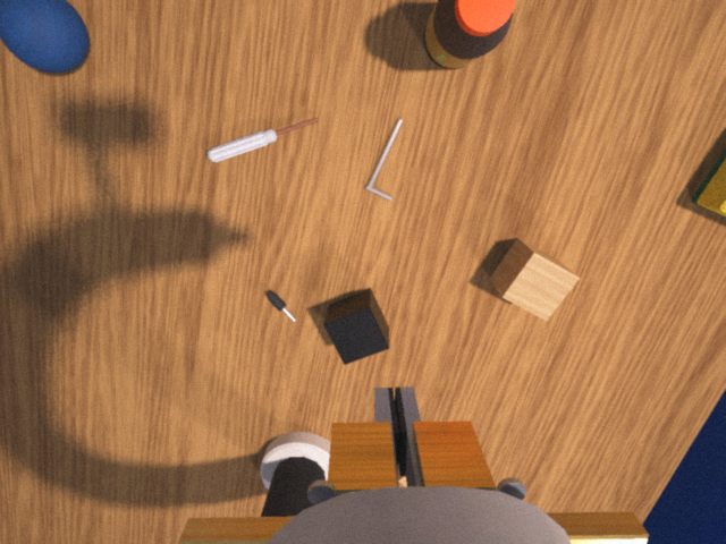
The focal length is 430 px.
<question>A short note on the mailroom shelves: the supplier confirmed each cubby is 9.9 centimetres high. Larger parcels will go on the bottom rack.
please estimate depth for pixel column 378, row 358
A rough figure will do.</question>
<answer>44 centimetres.</answer>
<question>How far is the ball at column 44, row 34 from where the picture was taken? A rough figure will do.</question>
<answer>30 centimetres.</answer>
